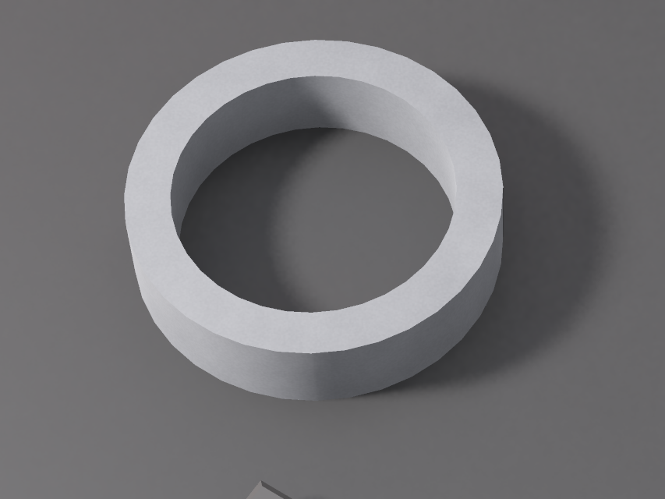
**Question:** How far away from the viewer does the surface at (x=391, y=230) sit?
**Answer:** roughly 77.1 centimeters

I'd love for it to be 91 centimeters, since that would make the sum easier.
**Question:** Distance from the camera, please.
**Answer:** roughly 77.1 centimeters

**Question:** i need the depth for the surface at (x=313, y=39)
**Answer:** roughly 80.8 centimeters

